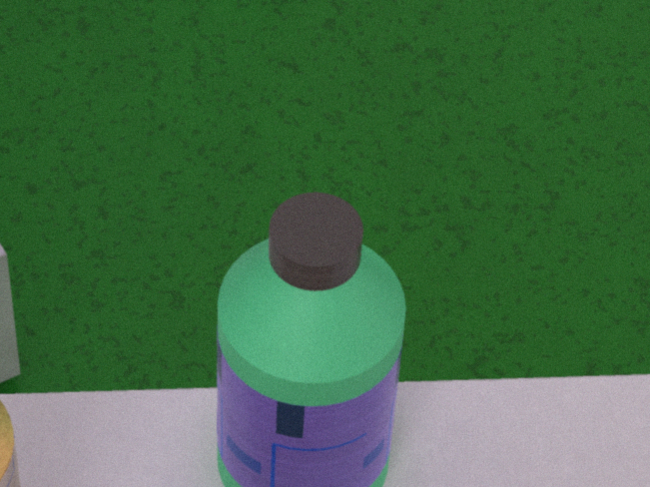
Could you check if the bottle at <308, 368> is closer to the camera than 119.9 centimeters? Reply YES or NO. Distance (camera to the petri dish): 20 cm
YES.
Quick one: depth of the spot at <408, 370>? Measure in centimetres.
186.1
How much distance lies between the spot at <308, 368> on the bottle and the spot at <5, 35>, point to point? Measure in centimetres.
132.6
